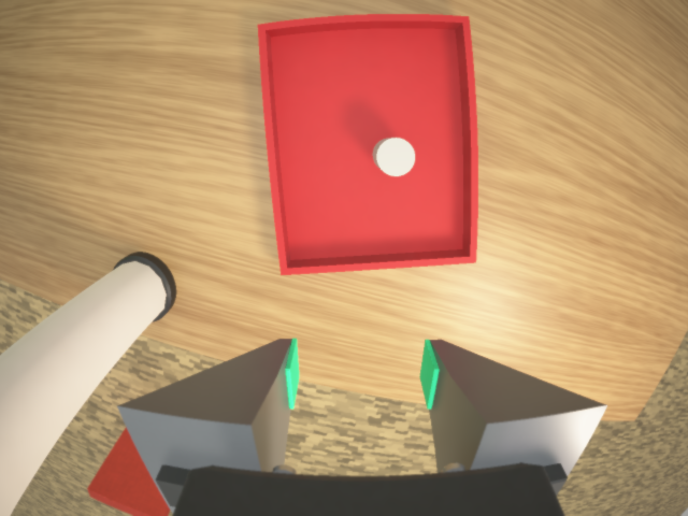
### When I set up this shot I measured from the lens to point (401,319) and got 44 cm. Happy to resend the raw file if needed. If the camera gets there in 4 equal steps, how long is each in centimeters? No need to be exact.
11

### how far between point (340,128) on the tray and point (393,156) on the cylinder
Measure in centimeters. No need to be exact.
7

